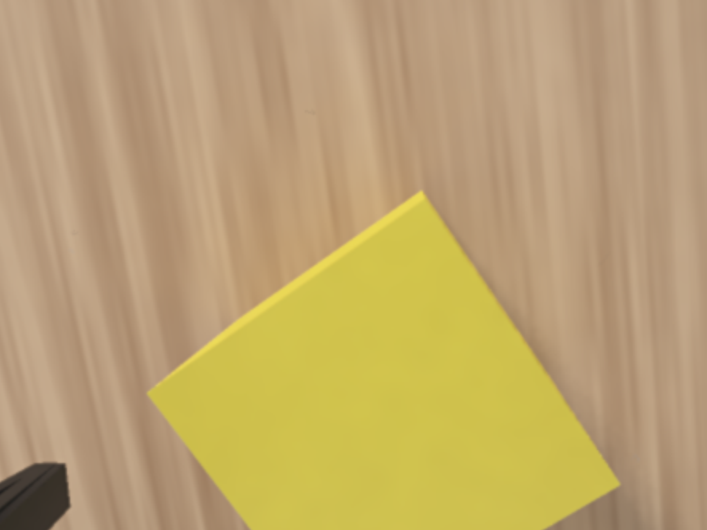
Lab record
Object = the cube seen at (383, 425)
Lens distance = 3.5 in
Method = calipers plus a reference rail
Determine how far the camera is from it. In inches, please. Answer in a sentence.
The distance between the lens and the cube seen at (383, 425) is 3.5 in.
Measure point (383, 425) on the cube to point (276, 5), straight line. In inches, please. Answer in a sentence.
In the real scene, point (383, 425) on the cube and point (276, 5) are separated by 3.3 in, point to point.
